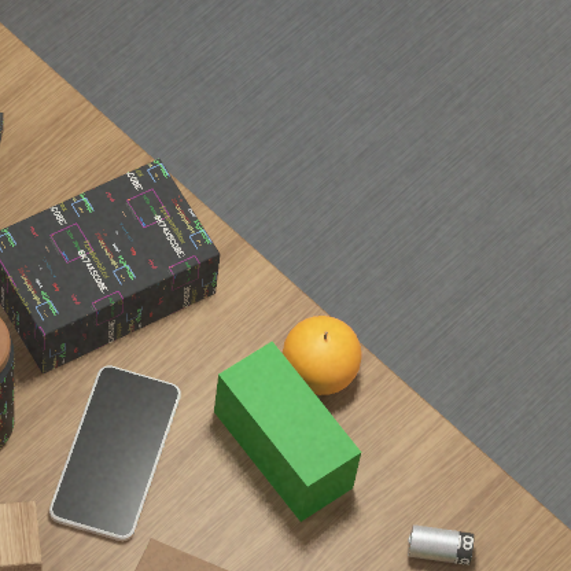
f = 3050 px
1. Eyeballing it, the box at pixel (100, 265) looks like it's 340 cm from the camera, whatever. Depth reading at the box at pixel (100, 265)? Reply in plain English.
247 cm or so.
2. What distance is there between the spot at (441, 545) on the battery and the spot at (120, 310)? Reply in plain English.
approx 32 cm
